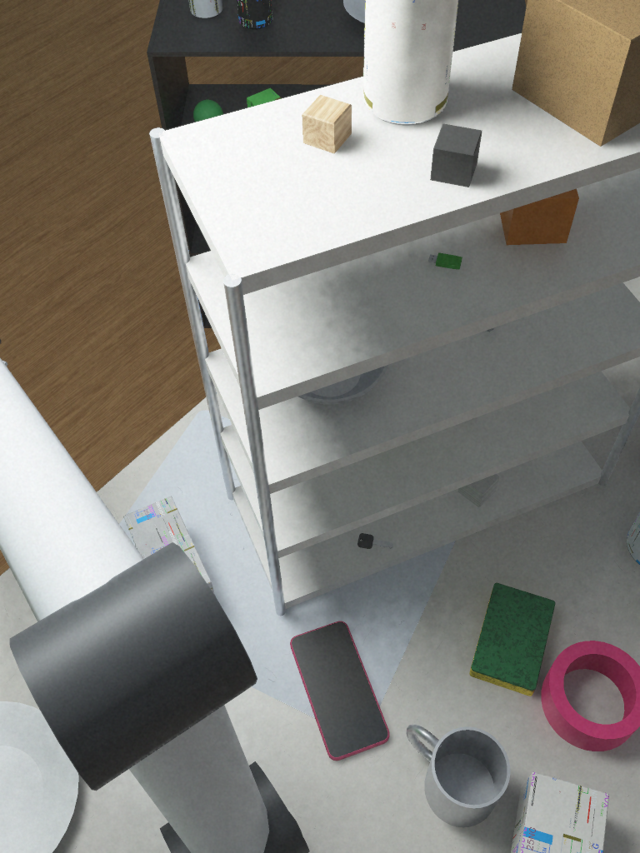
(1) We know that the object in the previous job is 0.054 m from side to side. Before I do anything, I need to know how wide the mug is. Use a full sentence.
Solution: The mug has a width of 0.088 m.
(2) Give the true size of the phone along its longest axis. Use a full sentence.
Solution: The longest visible dimension of the phone is 0.147 m.
